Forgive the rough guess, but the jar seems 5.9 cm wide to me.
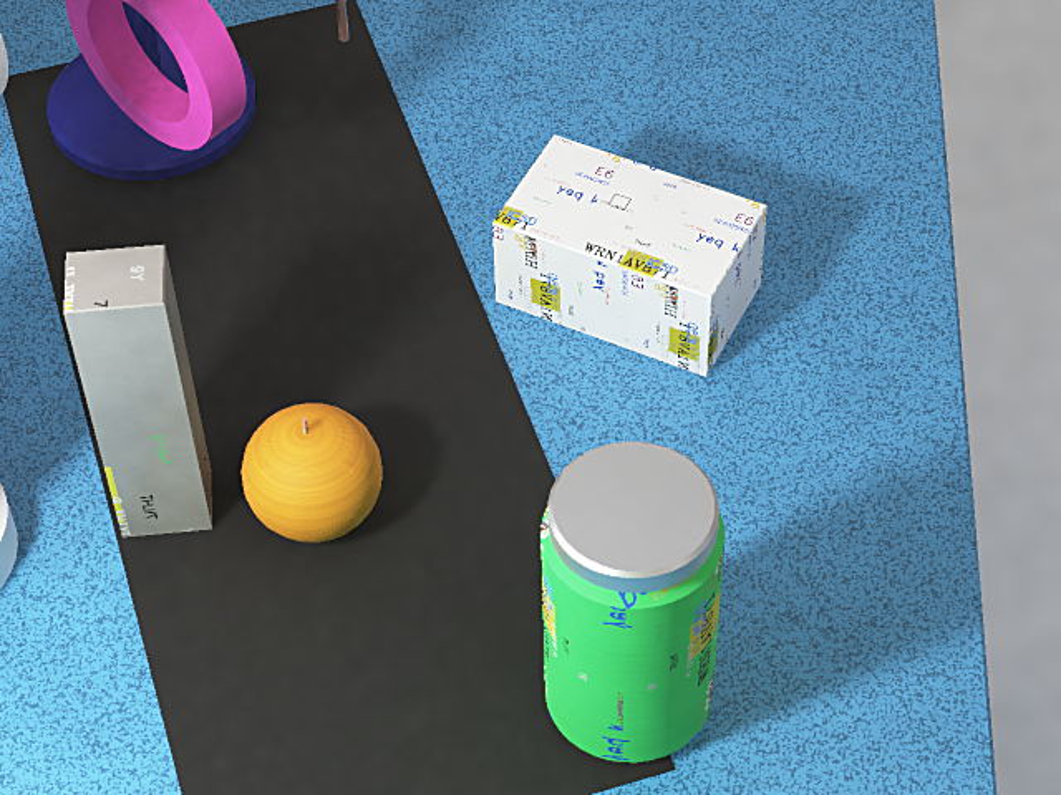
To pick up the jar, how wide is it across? ~7.8 cm
